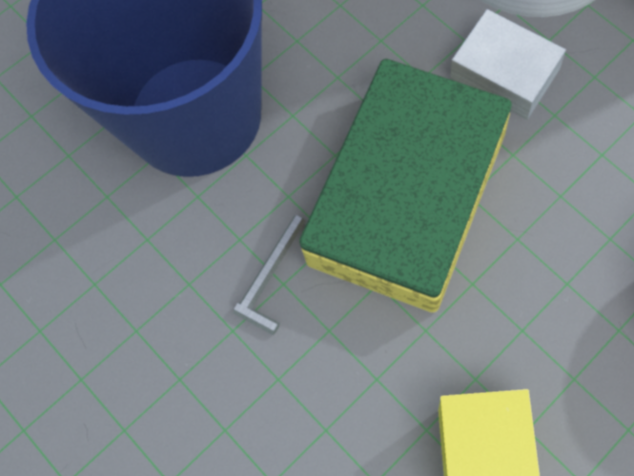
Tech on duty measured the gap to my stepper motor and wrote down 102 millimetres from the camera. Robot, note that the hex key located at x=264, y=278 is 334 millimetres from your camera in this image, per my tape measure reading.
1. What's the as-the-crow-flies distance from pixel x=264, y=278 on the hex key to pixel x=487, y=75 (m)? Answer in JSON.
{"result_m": 0.115}
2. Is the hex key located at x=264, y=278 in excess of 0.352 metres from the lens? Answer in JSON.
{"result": false}
